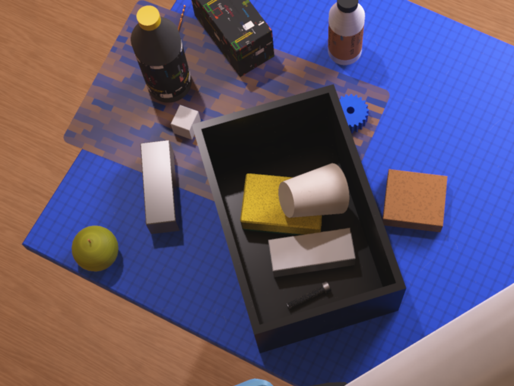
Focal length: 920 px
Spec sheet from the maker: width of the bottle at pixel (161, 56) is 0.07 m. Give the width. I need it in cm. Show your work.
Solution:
True size ≈ 7.0 cm (given)
There's nothing to calculate: the width is 7.0 cm.
